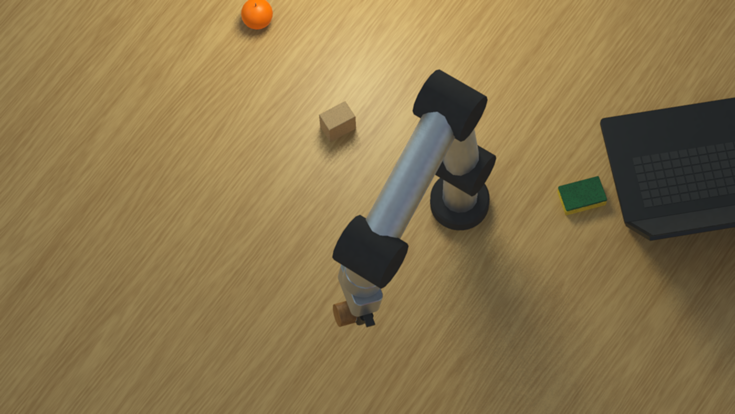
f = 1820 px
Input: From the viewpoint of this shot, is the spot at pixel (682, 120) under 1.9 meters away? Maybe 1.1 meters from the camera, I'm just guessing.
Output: no
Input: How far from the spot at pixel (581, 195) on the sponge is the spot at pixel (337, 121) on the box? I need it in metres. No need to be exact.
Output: ~0.5 meters
